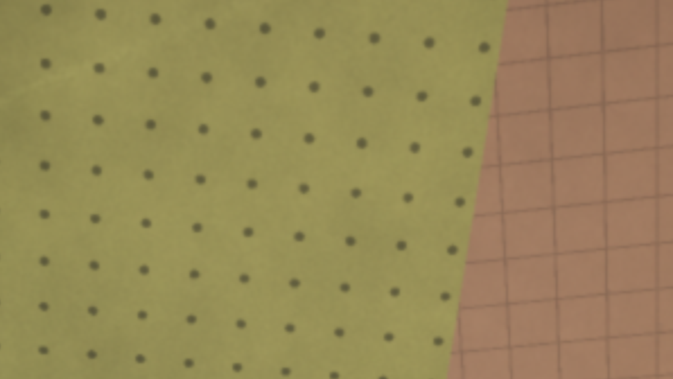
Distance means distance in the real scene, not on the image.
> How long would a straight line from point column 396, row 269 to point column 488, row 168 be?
2.4 centimeters
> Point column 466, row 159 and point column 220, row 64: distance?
4.4 centimeters
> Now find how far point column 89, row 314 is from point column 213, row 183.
3.4 centimeters
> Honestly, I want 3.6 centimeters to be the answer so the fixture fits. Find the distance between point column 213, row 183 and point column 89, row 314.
3.4 centimeters
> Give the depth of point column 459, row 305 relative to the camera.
15.7 centimeters
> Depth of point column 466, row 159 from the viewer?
14.8 centimeters
